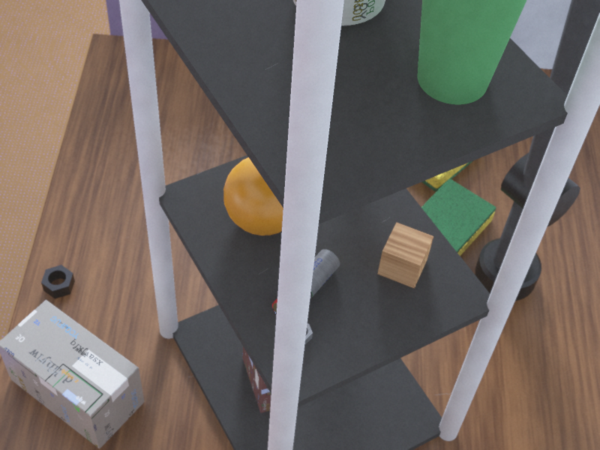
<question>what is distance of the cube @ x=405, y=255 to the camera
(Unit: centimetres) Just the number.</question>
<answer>78.9</answer>
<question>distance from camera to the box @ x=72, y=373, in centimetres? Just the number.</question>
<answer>93.5</answer>
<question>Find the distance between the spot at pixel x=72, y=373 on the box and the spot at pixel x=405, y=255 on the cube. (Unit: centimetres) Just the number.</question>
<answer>36.9</answer>
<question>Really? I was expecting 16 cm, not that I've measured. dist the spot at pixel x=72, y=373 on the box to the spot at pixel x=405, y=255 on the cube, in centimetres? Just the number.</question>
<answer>36.9</answer>
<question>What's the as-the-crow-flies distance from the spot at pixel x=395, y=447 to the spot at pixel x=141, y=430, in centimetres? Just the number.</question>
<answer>26.7</answer>
